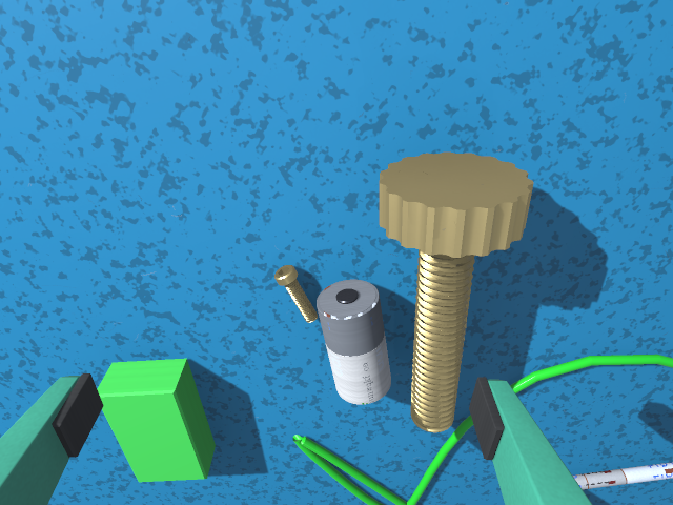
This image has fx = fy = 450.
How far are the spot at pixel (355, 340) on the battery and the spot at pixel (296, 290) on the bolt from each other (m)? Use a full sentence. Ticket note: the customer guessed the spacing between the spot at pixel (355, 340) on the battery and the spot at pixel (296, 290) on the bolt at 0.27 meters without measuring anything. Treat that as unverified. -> As the crow flies, the spot at pixel (355, 340) on the battery to the spot at pixel (296, 290) on the bolt is 0.033 meters.
